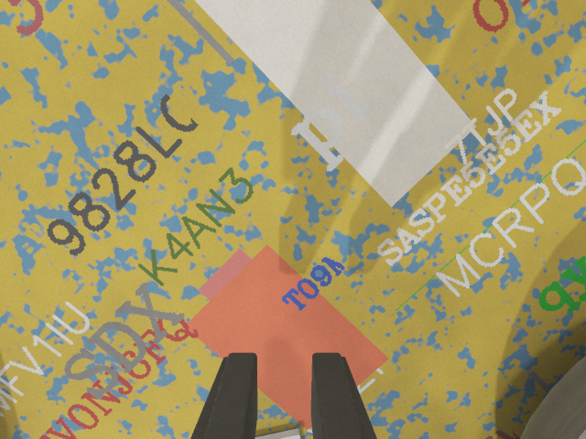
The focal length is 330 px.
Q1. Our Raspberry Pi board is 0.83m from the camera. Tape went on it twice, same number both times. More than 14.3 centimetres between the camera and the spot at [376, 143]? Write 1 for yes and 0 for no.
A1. 0

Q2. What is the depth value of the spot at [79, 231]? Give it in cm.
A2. about 11.6 centimetres

